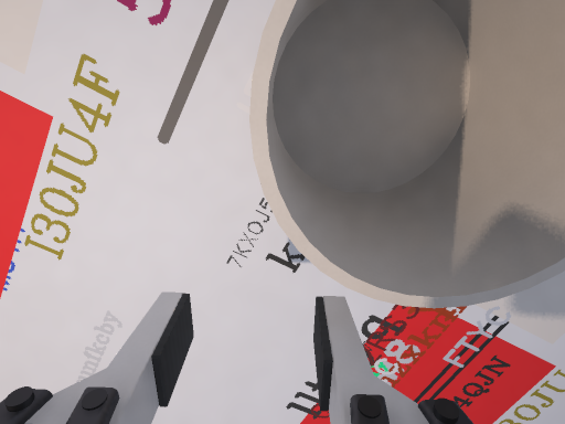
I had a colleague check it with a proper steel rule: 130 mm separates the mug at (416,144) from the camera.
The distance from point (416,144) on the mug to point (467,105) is 22 mm.
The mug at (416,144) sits 130 mm from the camera.
